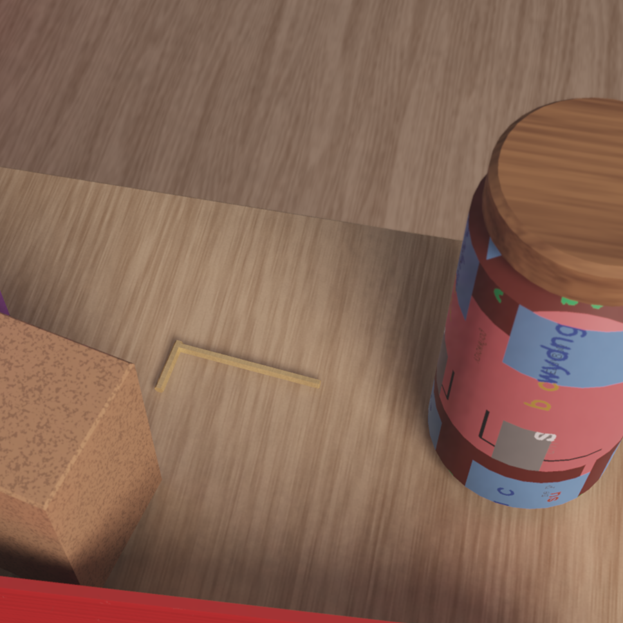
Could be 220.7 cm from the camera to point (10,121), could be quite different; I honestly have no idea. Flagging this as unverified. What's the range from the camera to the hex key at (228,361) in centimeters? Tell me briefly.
Roughly 37.7 cm from the viewpoint.
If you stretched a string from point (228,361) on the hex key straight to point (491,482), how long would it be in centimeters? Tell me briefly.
Roughly 10 cm.
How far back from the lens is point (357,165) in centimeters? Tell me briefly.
158.7 cm.
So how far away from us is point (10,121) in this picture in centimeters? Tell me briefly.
162.7 cm from the camera.
